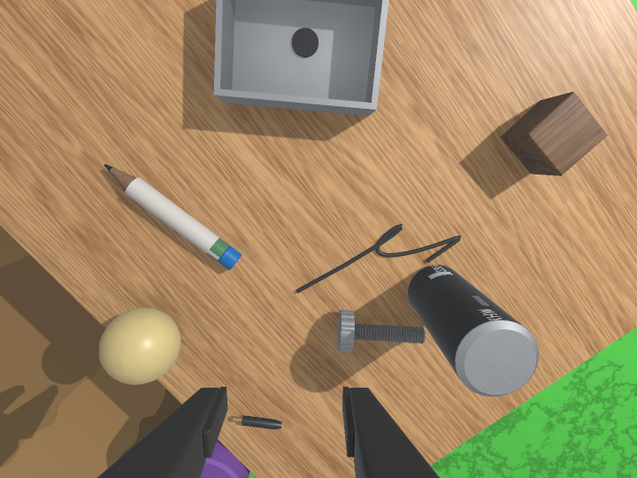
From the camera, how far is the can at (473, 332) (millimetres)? approx. 232 millimetres
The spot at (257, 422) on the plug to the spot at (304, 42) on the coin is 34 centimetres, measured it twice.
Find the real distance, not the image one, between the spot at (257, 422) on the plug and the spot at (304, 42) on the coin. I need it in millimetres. 340 millimetres
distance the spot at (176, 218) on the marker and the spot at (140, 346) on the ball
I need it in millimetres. approx. 104 millimetres
